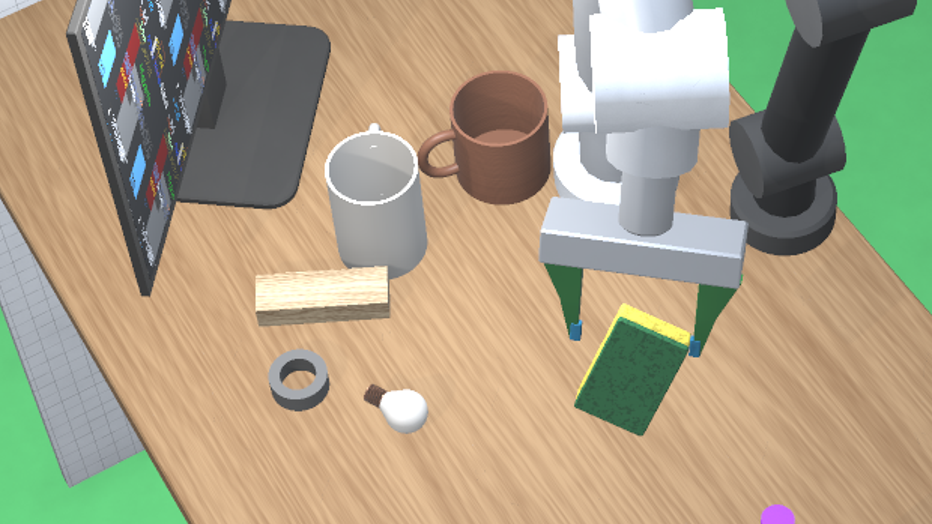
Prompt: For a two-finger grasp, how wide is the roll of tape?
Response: 5 centimetres

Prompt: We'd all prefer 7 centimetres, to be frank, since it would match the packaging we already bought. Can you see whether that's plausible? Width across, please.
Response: 5 centimetres

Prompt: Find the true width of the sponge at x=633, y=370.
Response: 6 centimetres

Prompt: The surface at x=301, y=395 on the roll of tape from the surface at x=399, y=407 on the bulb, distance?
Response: 9 centimetres

